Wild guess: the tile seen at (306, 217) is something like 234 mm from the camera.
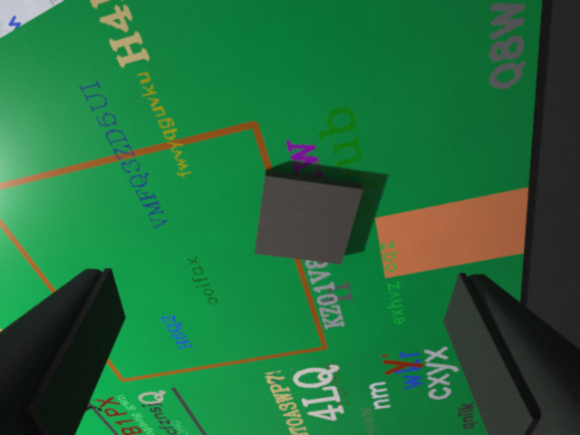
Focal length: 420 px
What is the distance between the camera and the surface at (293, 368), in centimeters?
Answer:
That's 28 centimetres.
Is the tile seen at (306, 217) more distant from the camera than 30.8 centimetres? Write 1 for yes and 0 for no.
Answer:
0
